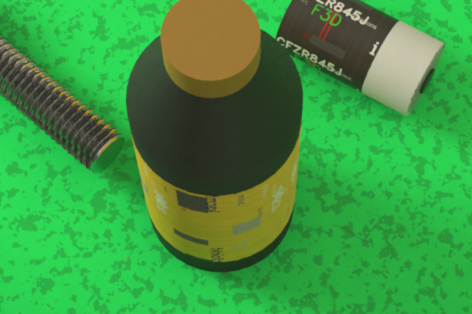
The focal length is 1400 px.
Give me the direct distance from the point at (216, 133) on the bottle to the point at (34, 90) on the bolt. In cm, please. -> 13.9 centimeters
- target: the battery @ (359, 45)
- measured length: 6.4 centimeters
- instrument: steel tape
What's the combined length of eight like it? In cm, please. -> 51.2 centimeters
